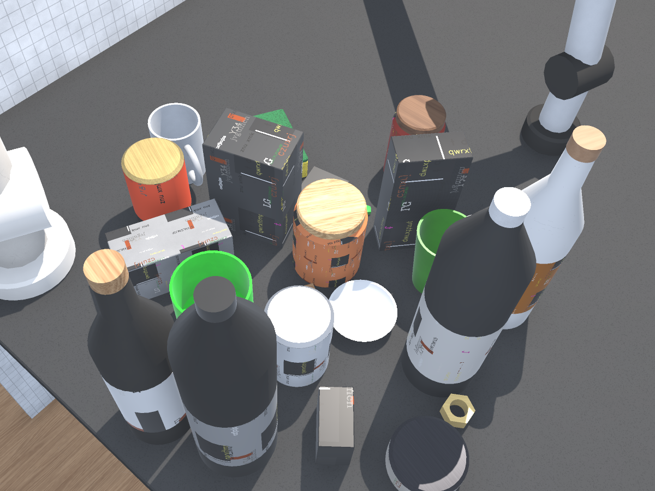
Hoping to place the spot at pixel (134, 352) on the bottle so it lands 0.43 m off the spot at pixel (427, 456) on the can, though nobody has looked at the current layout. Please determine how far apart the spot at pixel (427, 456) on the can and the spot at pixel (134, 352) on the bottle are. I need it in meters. 0.327
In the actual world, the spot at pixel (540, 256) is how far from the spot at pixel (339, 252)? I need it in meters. 0.222
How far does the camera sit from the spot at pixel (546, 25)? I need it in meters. 1.174
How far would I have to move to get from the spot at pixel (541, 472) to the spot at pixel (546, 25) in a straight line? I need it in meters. 0.776
